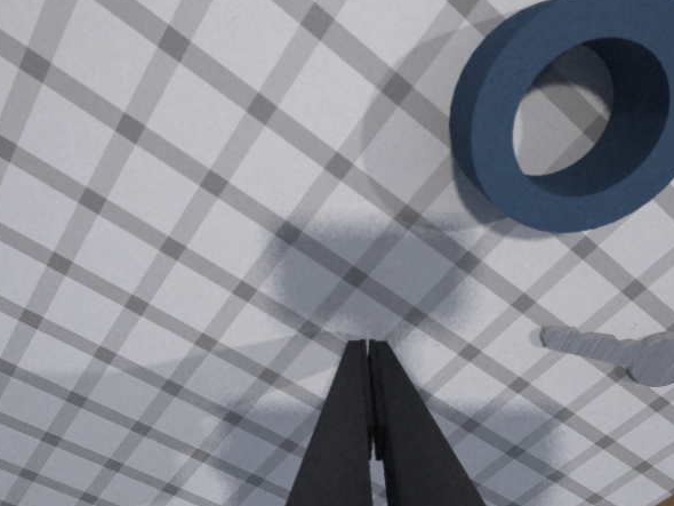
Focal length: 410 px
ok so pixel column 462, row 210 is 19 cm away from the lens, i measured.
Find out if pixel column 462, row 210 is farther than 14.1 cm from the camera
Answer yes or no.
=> yes
